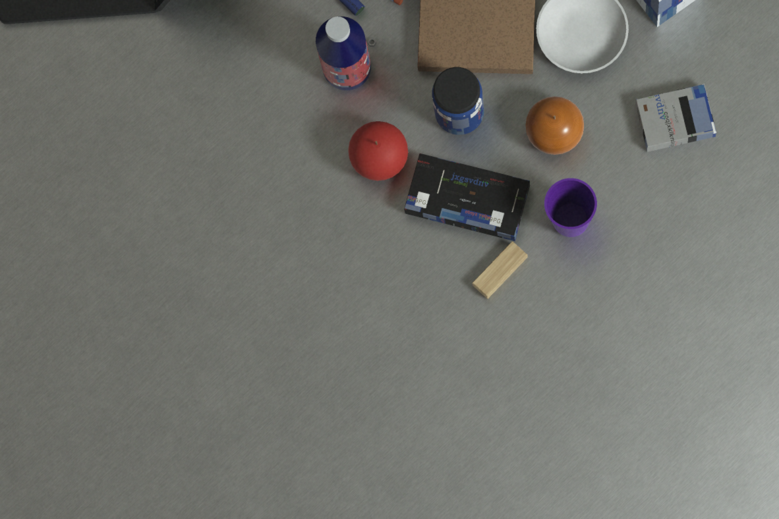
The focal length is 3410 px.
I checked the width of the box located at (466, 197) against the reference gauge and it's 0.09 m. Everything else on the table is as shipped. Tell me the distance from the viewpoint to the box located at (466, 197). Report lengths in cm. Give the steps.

True span = 9.0 cm (your figure)
Edges: (459, 226), (474, 167)
Span in the image = √((474 − 459)² + (226 − 167)²) = 61 px
Distance = focal length × true span / span in the image = 3410 × 9.0 / 61 = 503.1 cm
